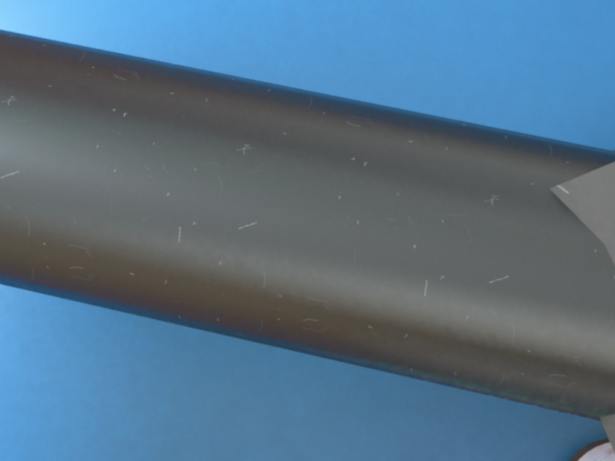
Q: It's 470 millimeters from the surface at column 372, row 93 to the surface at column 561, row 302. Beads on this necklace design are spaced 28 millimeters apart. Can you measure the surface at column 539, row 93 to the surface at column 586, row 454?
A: The vector from the surface at column 539, row 93 to the surface at column 586, row 454 has a length of 234 millimeters.
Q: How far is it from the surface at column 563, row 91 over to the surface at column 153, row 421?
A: Measured point to point, the surface at column 563, row 91 and the surface at column 153, row 421 are 342 millimeters apart.
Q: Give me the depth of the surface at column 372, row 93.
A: The range from the camera to the surface at column 372, row 93 is 865 millimeters.
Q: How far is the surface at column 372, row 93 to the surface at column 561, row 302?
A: The vector from the surface at column 372, row 93 to the surface at column 561, row 302 has a length of 470 millimeters.
